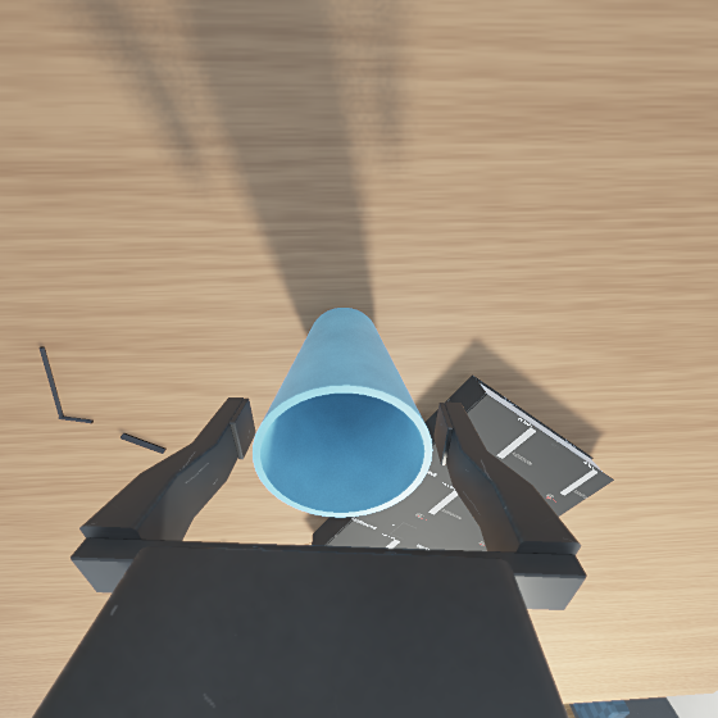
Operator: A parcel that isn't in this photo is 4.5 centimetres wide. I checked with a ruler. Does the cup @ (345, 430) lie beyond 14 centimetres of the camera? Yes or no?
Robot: Yes.
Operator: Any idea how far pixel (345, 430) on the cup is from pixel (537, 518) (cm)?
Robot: A string stretched from pixel (345, 430) on the cup to pixel (537, 518) would measure 11 centimetres.
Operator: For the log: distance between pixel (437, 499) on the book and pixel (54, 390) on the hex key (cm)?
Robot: The 3D distance between pixel (437, 499) on the book and pixel (54, 390) on the hex key comes to 32 centimetres.
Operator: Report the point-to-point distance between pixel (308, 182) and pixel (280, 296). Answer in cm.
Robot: The 3D distance between pixel (308, 182) and pixel (280, 296) comes to 7 centimetres.
